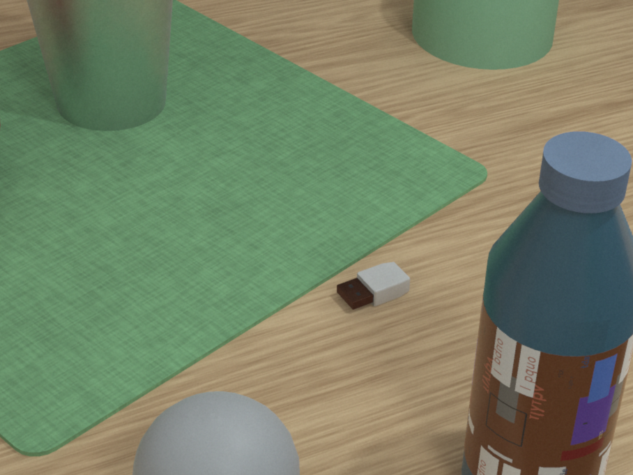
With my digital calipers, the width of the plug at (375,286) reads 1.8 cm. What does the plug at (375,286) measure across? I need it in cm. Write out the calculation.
Physical size ≈ 1.8 cm (from the question)
There's nothing to calculate: the width is 1.8 cm.
